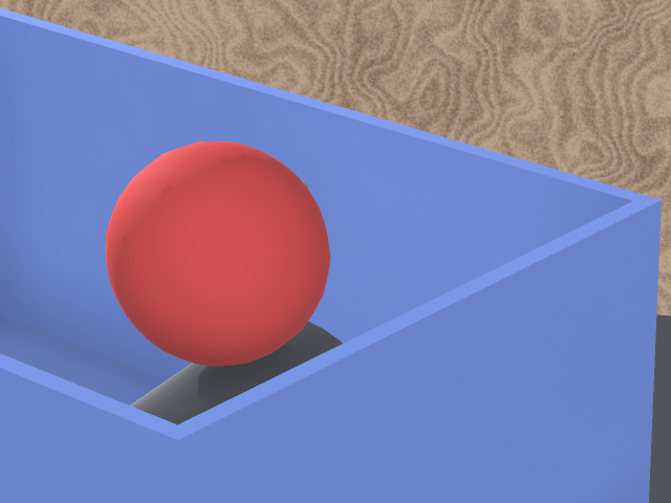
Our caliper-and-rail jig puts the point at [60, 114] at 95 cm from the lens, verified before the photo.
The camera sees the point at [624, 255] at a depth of 79 cm.
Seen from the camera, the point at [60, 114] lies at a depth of 95 cm.
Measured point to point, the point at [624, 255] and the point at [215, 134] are 17 cm apart.
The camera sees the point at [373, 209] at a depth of 86 cm.
